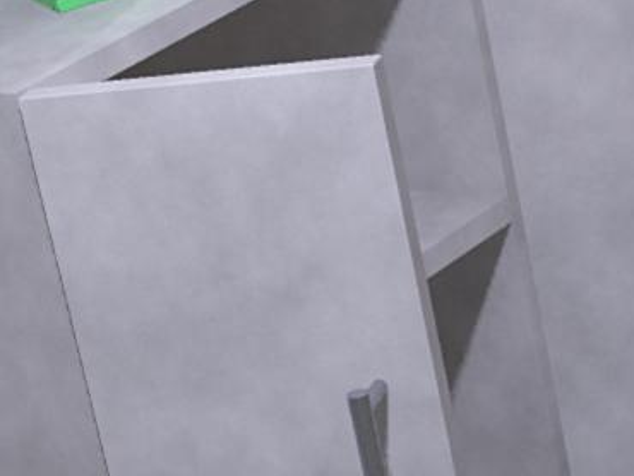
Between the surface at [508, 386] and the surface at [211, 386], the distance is 0.4 m.
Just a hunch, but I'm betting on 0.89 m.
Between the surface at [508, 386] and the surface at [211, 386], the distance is 0.4 m.
